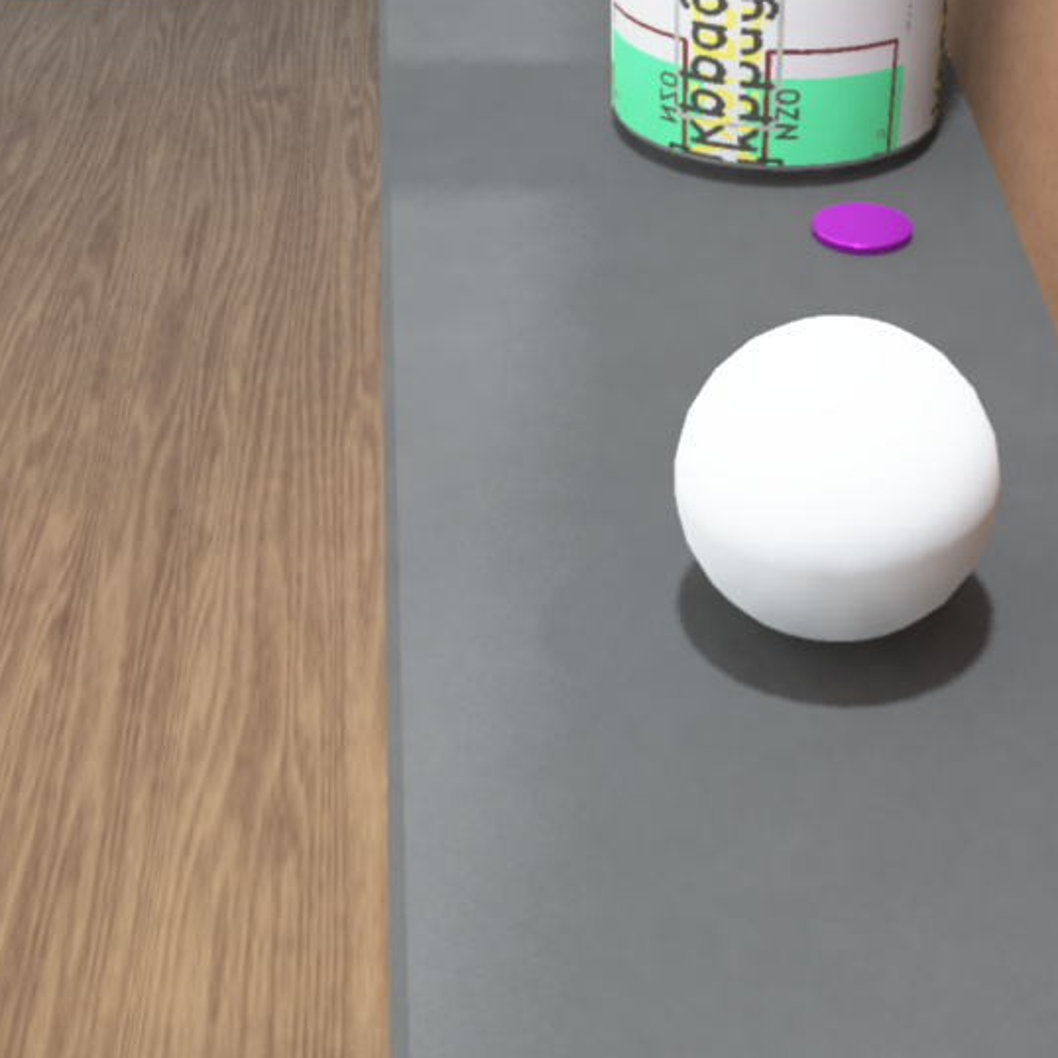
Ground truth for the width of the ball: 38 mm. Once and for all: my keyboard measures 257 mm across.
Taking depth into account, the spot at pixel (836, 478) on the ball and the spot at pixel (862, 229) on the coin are 129 mm apart.
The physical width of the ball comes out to 38 mm.
